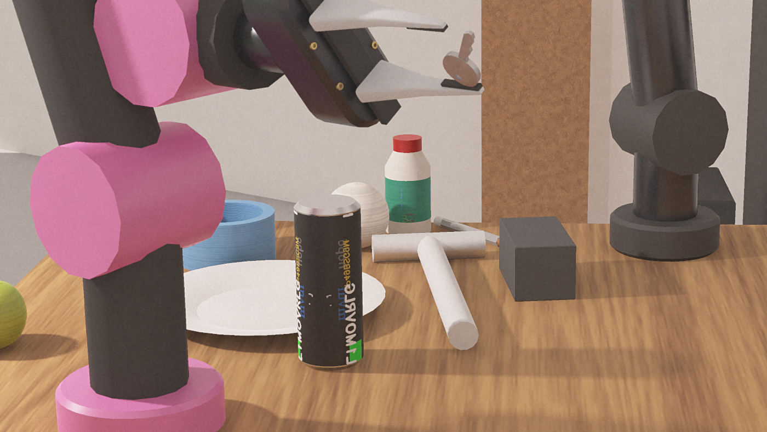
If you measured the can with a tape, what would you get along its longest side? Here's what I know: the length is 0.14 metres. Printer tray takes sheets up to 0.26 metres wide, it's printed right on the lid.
0.14 metres

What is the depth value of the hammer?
approximately 1.42 metres

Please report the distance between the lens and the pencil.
approximately 1.62 metres

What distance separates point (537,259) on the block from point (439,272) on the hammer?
approximately 0.09 metres

